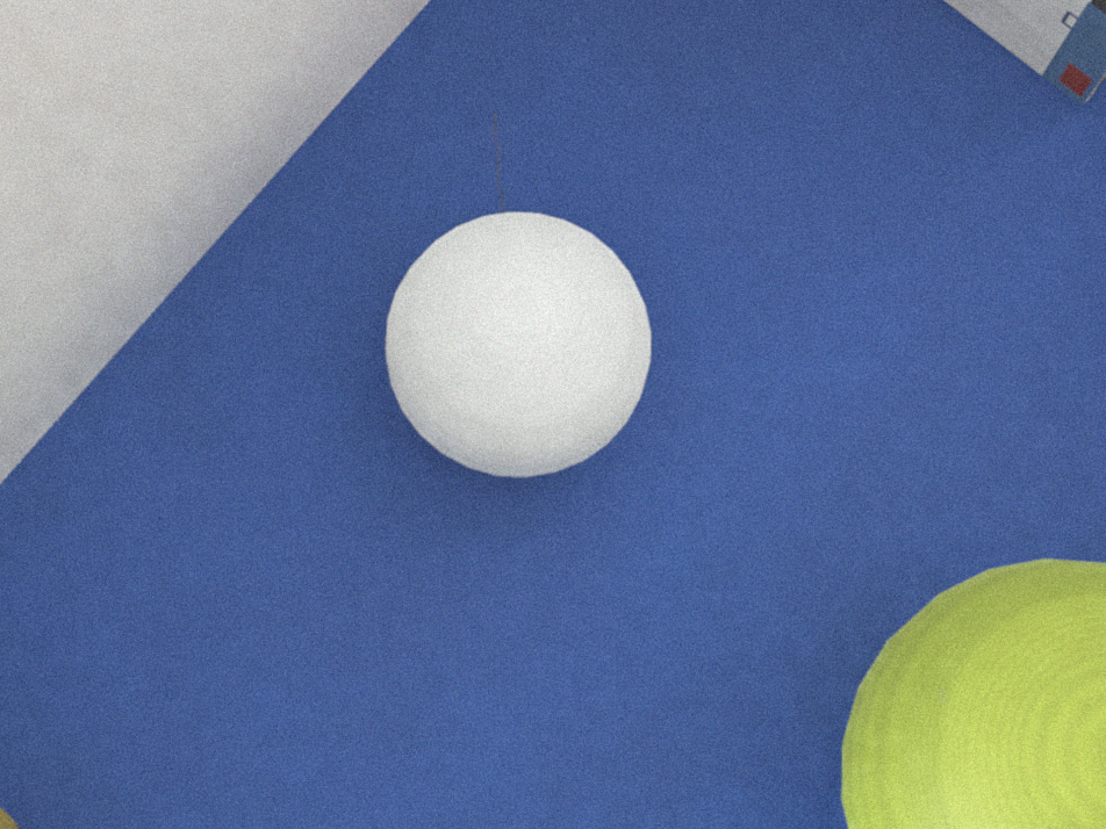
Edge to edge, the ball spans 3.9 centimetres.
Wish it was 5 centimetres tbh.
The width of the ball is 3.9 centimetres.
